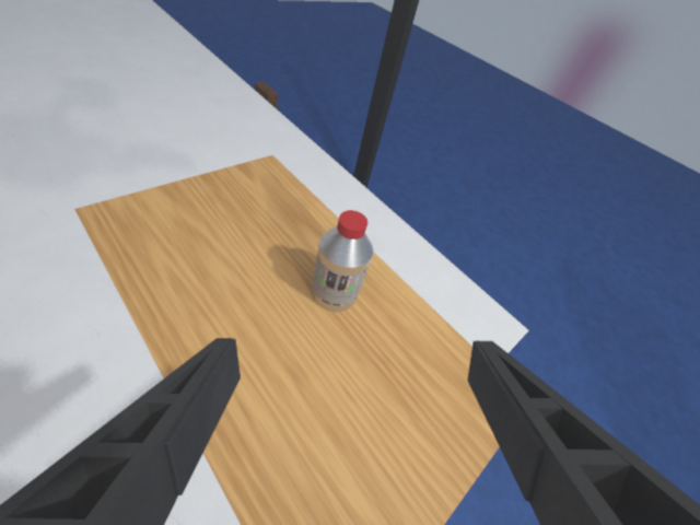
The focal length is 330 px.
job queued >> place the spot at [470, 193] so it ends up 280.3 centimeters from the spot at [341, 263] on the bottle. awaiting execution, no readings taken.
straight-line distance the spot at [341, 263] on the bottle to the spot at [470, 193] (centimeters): 216.2
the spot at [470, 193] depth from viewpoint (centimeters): 227.2
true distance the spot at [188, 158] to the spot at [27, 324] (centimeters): 32.4
